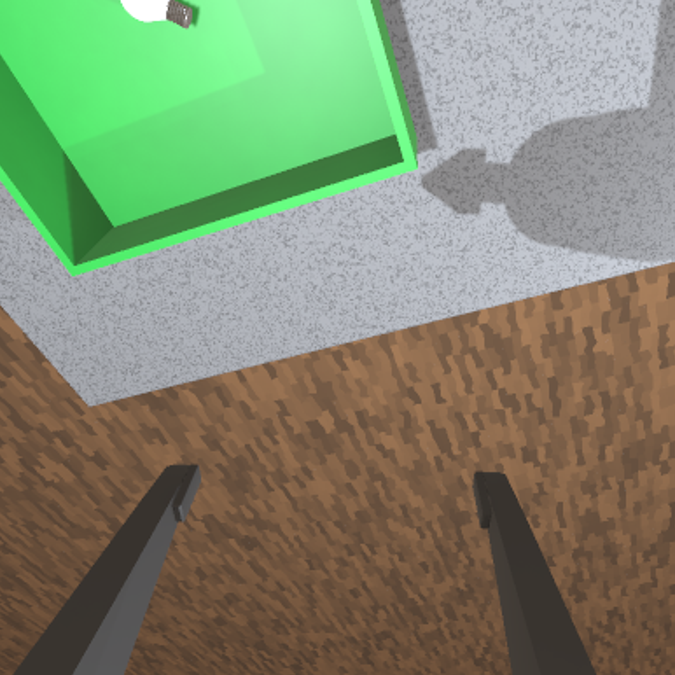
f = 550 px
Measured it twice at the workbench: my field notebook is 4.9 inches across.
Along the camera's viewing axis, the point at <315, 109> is 17.3 inches out.
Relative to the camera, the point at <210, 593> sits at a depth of 99.2 inches.
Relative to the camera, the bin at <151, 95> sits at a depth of 17.7 inches.
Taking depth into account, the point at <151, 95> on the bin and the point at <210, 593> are 99.4 inches apart.
